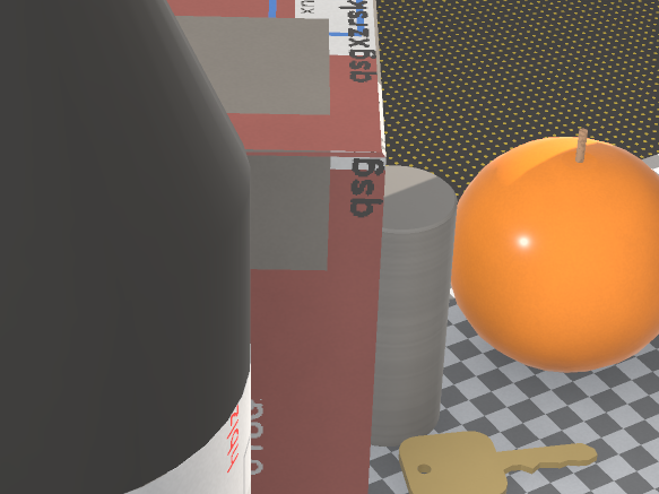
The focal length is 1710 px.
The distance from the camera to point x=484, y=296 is 49 centimetres.
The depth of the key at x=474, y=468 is 48 centimetres.
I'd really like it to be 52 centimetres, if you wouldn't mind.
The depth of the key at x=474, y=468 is 48 centimetres.
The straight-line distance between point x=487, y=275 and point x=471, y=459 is 5 centimetres.
